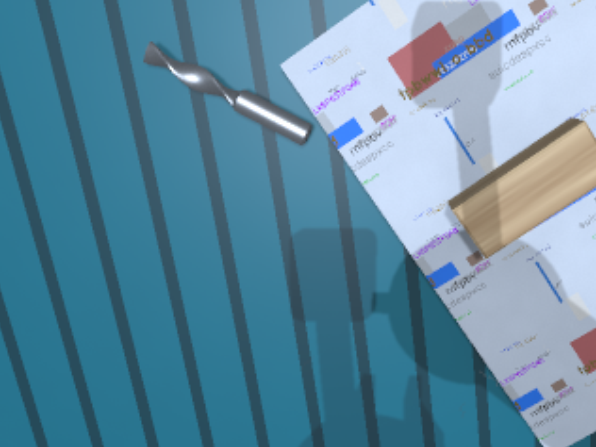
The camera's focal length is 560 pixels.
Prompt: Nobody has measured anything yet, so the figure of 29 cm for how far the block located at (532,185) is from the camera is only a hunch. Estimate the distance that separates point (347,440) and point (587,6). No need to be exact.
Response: 25 cm

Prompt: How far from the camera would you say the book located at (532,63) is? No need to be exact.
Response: 24 cm

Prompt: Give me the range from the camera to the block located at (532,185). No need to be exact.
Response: 23 cm

